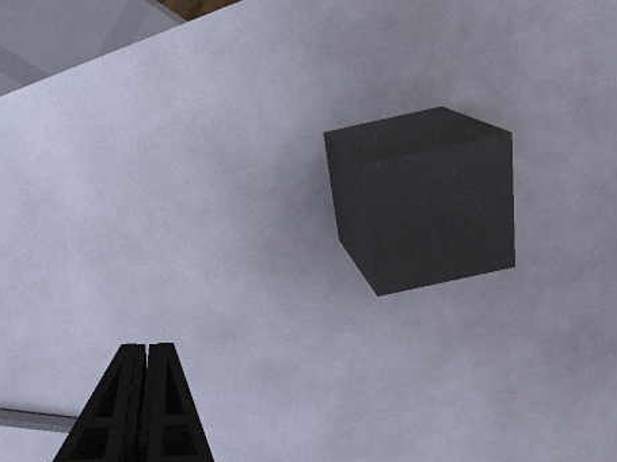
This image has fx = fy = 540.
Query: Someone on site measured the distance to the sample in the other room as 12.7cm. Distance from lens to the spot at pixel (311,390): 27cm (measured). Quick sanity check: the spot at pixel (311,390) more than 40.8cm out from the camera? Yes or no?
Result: no
